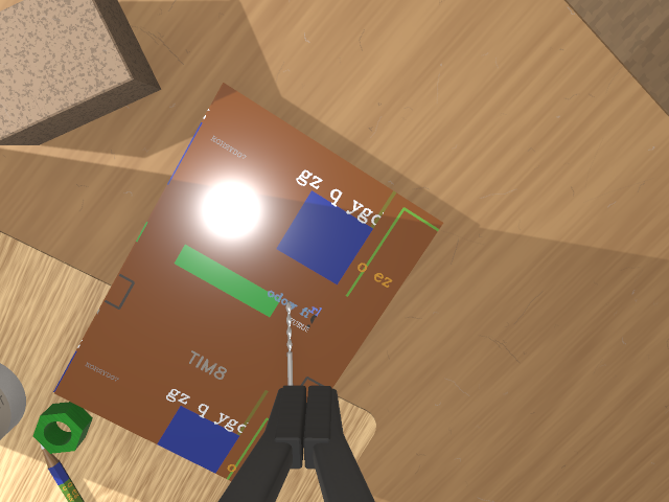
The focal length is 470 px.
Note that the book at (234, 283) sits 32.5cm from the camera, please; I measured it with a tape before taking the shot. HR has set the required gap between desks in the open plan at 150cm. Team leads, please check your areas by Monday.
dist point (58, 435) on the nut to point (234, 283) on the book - 18.5cm
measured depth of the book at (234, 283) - 32.5cm
